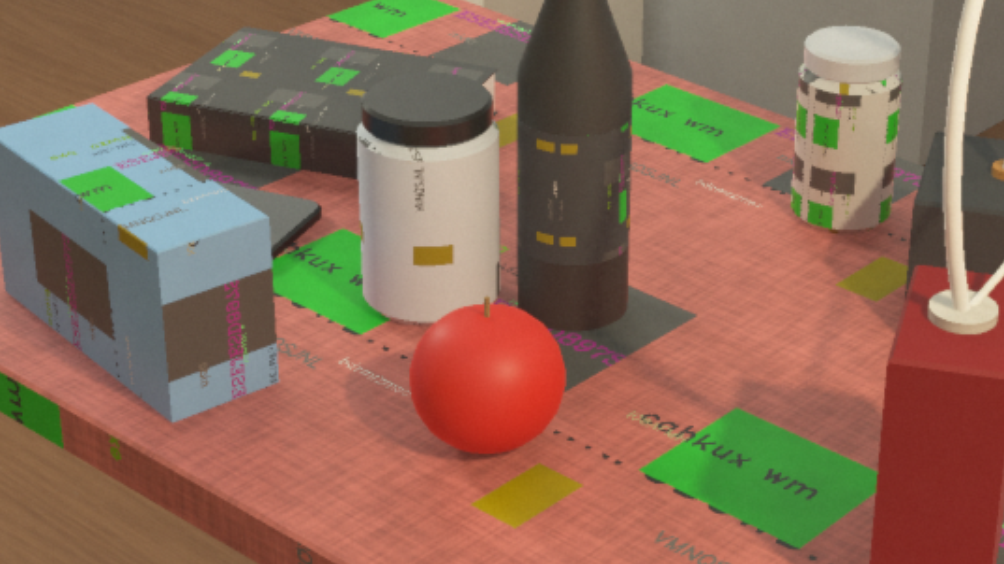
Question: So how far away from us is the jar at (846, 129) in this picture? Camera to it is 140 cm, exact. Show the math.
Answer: Distance = 140.0 cm (as stated)
There's nothing to calculate: the depth is 140.0 cm.
